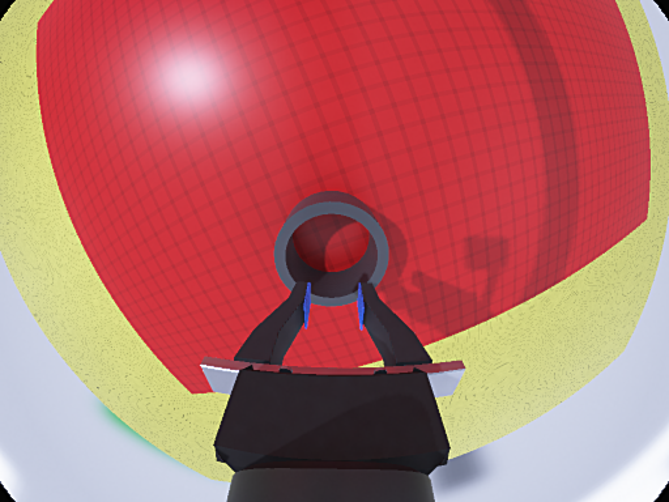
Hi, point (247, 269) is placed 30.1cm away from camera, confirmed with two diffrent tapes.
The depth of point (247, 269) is 30.1cm.
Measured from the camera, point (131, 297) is 31.9cm away.
